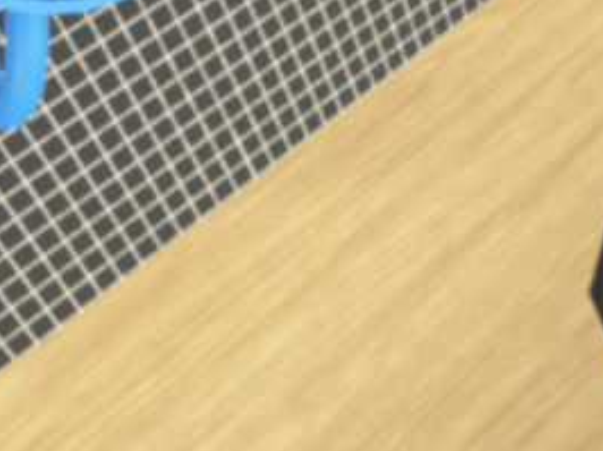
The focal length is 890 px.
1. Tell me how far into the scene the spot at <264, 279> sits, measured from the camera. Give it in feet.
Seen from the camera, the spot at <264, 279> lies at a depth of 4.7 feet.
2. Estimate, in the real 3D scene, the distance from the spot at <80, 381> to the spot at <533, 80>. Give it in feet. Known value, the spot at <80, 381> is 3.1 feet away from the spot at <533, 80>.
From the spot at <80, 381> to the spot at <533, 80> it is 3.1 feet.
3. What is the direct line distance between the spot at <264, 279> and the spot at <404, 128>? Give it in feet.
The segment joining the spot at <264, 279> and the spot at <404, 128> has a length of 1.1 feet.
